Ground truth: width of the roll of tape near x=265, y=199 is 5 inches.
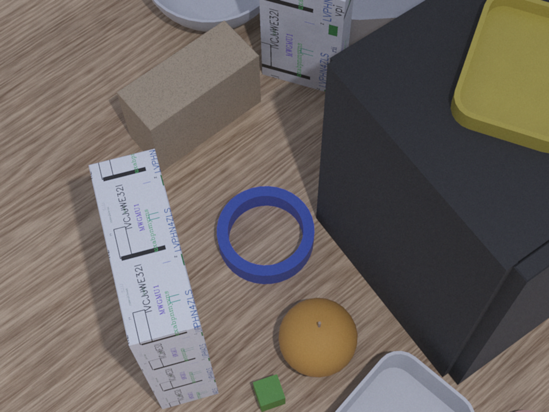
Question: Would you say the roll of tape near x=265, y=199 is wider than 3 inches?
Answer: Yes

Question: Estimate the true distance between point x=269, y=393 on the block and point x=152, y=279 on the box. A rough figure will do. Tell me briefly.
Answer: 11 inches

